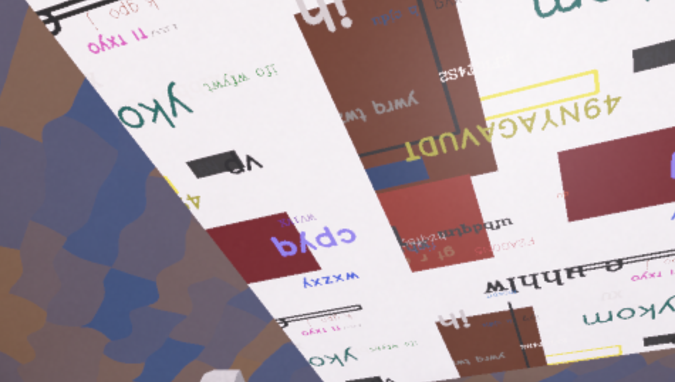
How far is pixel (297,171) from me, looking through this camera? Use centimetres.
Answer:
21.2 cm
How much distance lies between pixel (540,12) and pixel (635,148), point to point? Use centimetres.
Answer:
6.7 cm
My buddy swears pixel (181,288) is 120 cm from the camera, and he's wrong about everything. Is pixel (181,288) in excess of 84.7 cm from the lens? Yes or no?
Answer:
no
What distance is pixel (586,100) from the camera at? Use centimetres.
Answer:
17.3 cm
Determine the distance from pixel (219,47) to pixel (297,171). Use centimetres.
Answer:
5.5 cm
